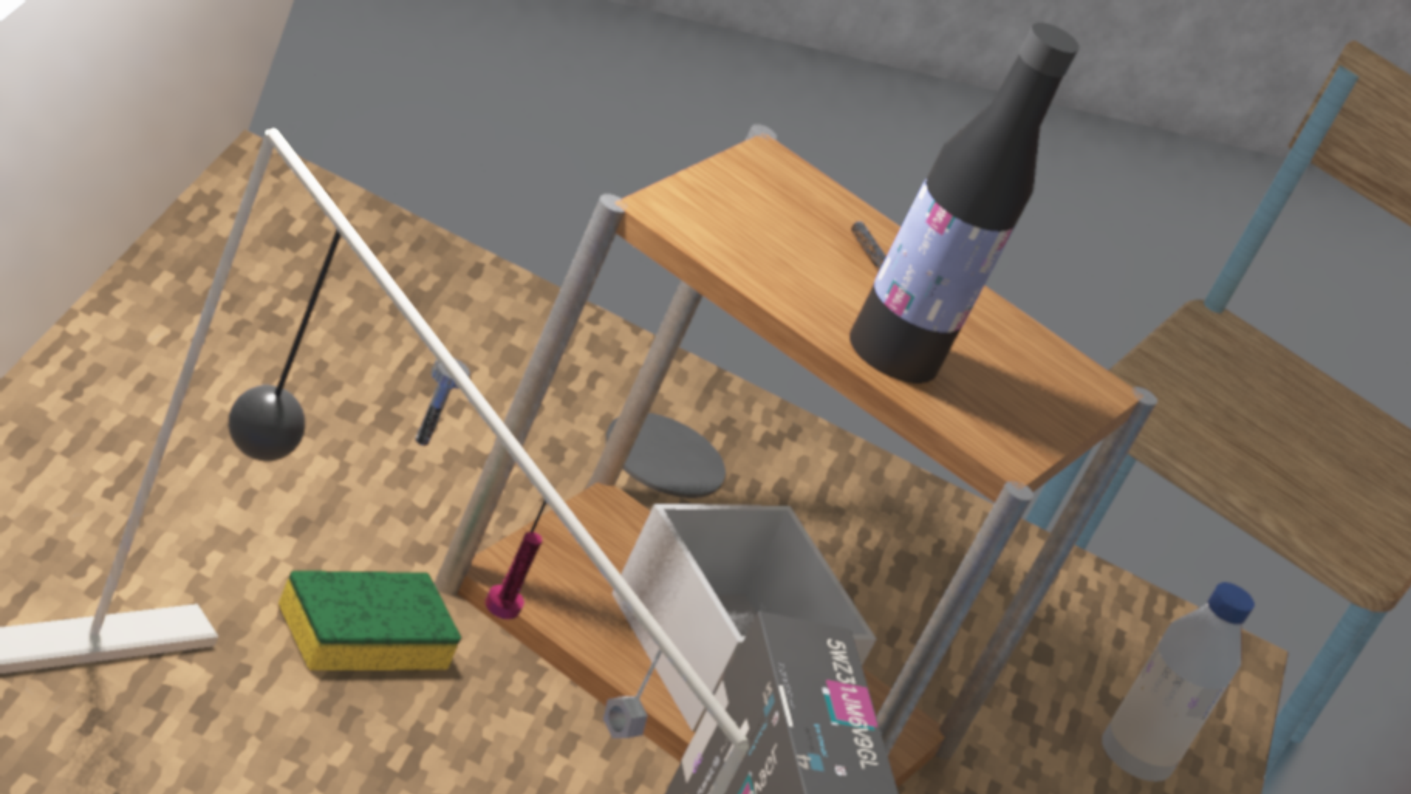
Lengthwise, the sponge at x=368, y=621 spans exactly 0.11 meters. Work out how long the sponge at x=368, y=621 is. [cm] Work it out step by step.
Actual size ≈ 11.0 cm (from the question)
So the length is 11.0 cm.
